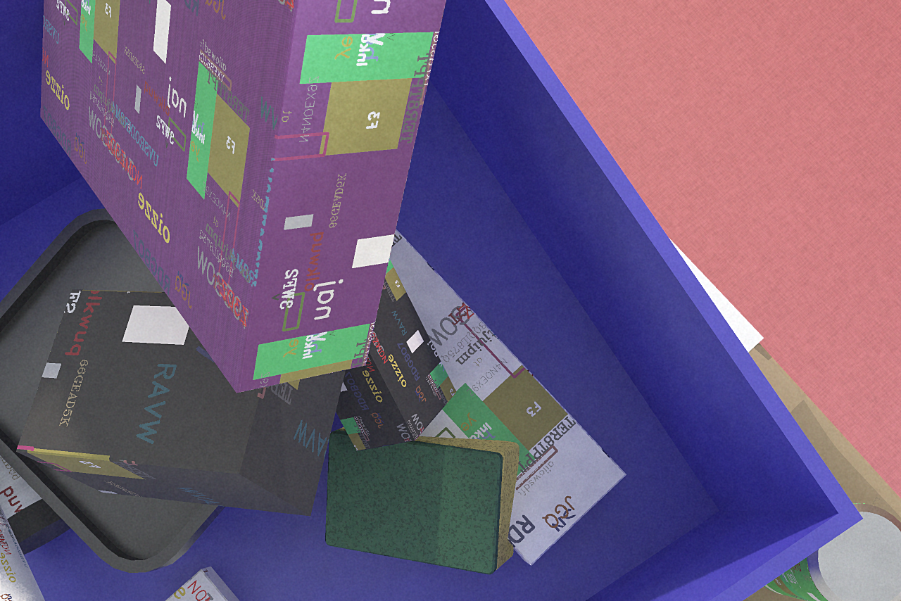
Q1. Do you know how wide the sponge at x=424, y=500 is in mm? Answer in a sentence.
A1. The physical width of the sponge at x=424, y=500 comes out to 68 millimetres.

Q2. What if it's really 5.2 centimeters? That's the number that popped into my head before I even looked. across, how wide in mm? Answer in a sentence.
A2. The width across the sponge at x=424, y=500 works out to 68 millimetres.

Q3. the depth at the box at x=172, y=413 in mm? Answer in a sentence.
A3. The box at x=172, y=413 sits 512 millimetres from the camera.

